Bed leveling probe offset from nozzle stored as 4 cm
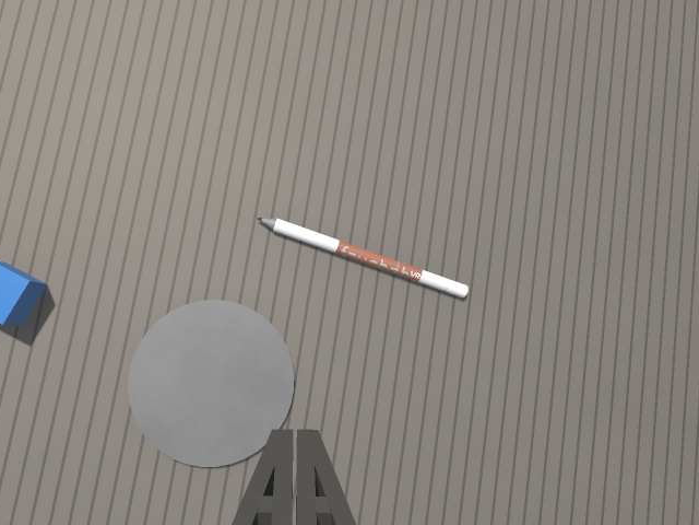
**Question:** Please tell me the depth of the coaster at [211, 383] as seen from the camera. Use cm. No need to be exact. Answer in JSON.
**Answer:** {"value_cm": 28}

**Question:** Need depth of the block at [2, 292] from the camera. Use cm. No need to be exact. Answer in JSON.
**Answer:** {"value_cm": 25}

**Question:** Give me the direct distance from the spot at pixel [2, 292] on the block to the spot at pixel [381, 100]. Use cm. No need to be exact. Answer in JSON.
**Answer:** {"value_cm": 23}

